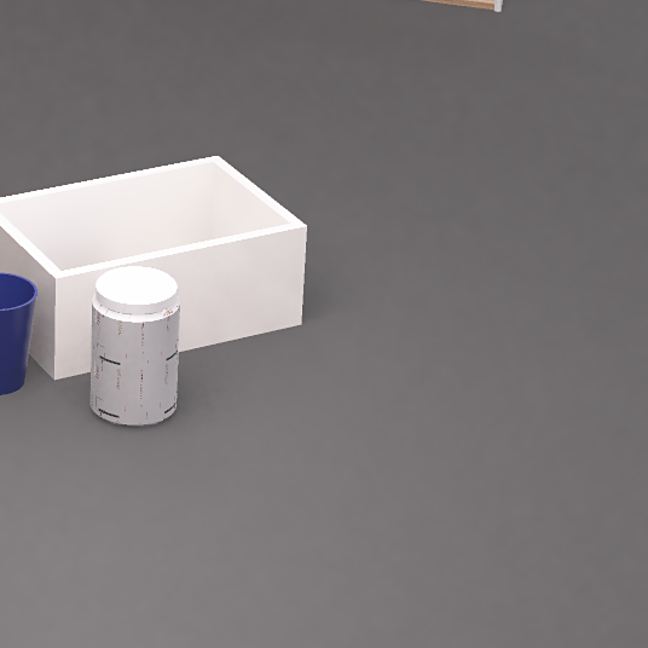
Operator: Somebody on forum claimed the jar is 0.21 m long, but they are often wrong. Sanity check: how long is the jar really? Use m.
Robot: 0.16
